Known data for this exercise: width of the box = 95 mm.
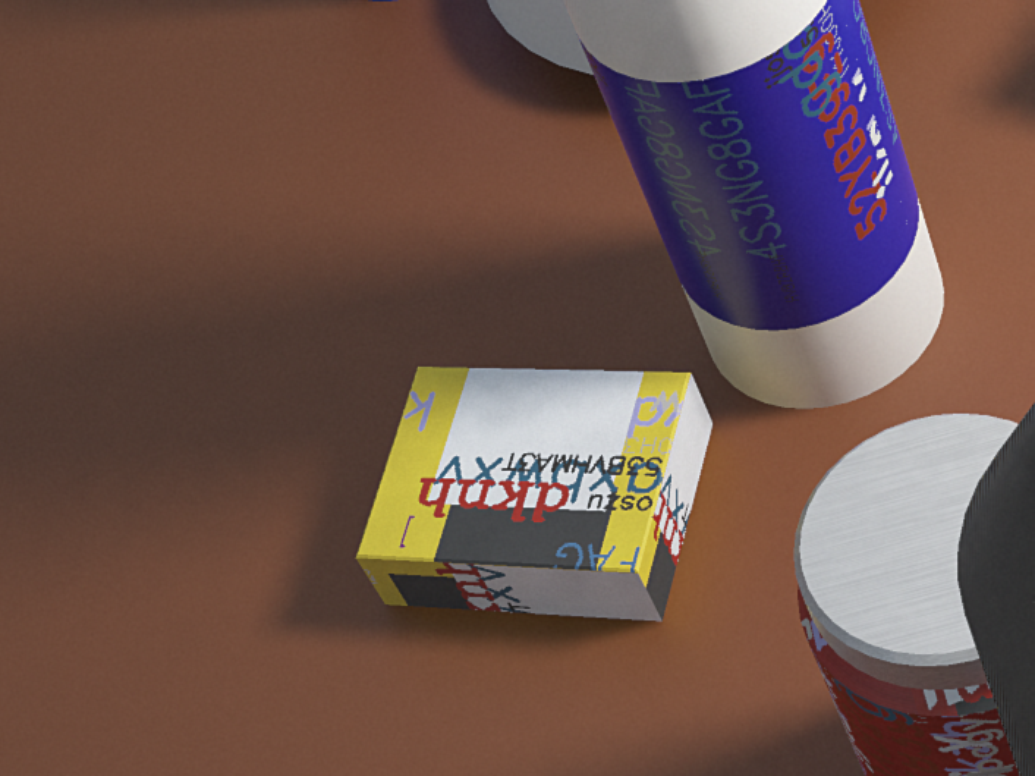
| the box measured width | 95 mm |
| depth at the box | 828 mm |
